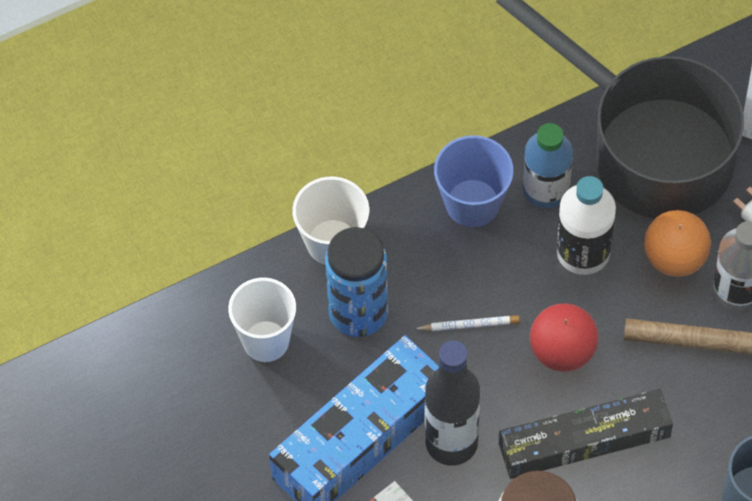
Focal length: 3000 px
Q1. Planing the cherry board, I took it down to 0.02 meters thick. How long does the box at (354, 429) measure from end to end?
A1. About 0.22 meters

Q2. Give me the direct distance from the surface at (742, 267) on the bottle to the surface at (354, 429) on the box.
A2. About 0.47 meters

